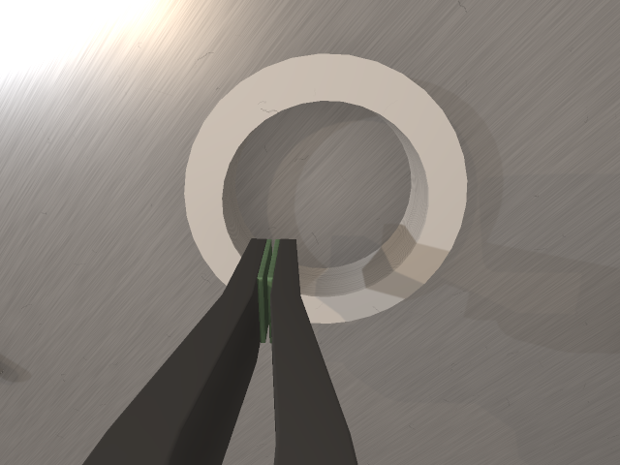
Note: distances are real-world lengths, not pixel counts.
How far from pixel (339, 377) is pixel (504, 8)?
Approx. 18.3 cm.
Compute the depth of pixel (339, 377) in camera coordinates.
Approx. 19.2 cm.
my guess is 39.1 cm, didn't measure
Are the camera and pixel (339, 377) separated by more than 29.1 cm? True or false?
False.
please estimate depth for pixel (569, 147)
Approx. 14.1 cm.
